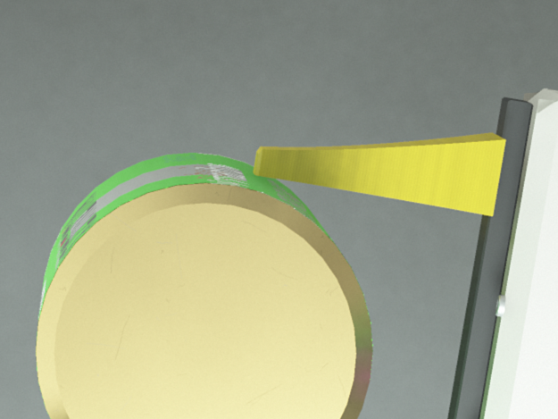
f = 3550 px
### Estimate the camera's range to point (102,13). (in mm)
About 1076 millimetres.

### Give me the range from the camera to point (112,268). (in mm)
Depth: 774 millimetres.

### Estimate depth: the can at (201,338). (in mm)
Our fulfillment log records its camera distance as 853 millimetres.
The camera is 853 millimetres from the can at (201,338).

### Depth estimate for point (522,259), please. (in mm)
899 millimetres from the camera.

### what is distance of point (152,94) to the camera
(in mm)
1175 millimetres from the camera.

